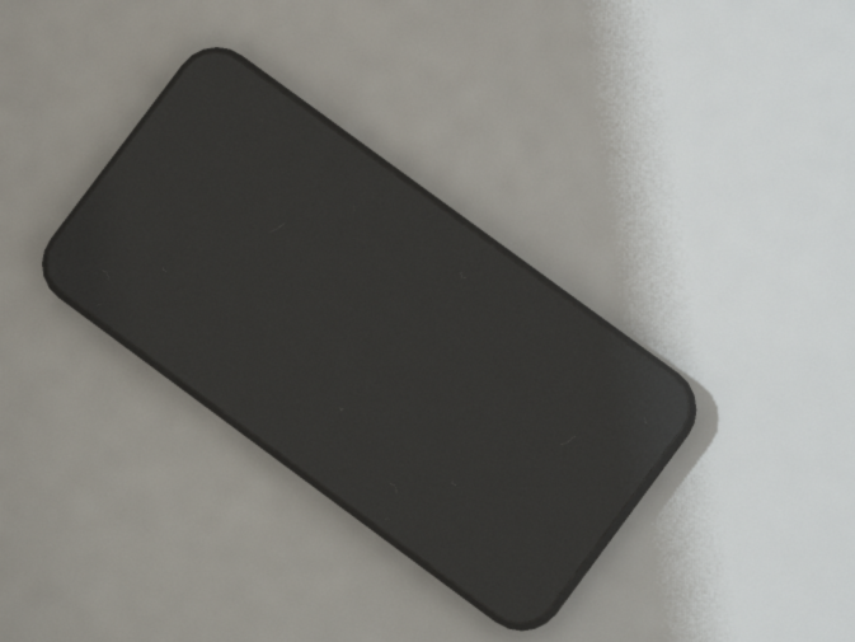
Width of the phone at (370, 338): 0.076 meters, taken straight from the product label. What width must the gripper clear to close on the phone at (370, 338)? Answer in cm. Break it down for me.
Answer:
Real size = 7.6 cm (given)
So the width is 7.6 cm.
